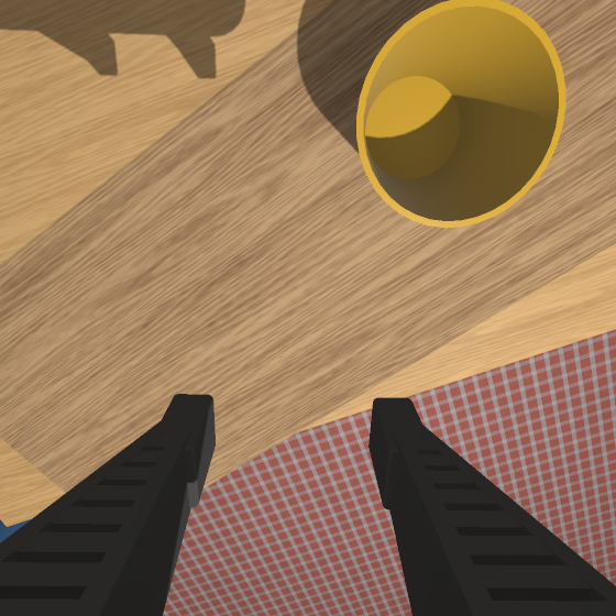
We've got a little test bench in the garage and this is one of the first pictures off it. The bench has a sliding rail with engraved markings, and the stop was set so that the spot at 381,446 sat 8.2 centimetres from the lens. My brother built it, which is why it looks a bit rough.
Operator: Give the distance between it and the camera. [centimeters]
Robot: 8.2
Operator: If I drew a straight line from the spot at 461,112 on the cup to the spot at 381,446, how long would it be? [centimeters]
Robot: 22.5
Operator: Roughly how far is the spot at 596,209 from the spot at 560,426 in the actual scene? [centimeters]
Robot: 125.9
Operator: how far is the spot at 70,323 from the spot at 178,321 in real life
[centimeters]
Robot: 7.2
